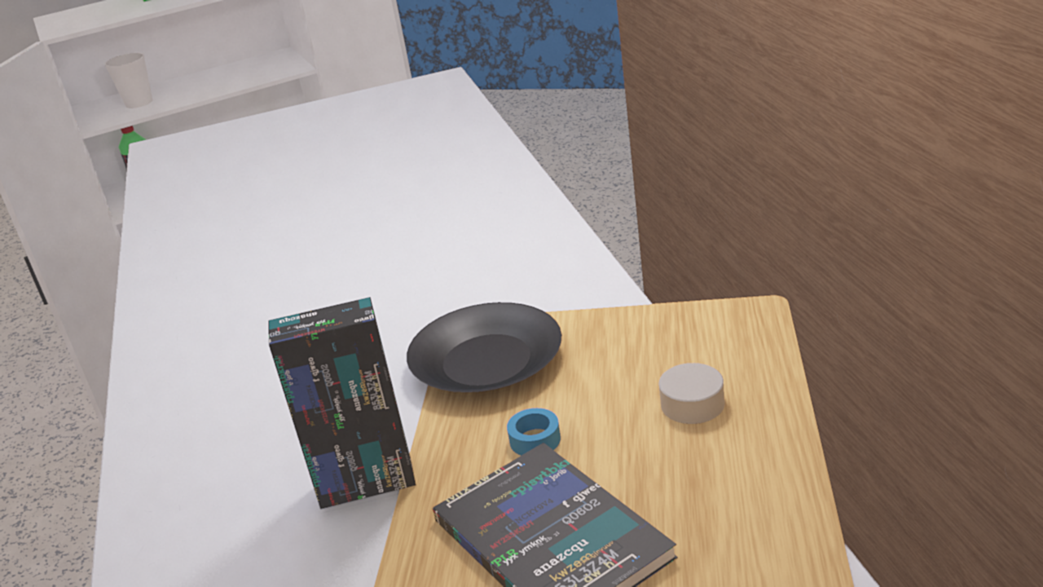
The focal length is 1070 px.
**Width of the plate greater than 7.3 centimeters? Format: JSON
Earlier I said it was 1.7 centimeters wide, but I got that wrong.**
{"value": true}

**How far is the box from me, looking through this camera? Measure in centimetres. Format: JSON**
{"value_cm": 89.7}

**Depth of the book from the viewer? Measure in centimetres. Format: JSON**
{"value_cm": 86.7}

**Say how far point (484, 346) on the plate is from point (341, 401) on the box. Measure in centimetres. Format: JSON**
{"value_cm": 25.7}

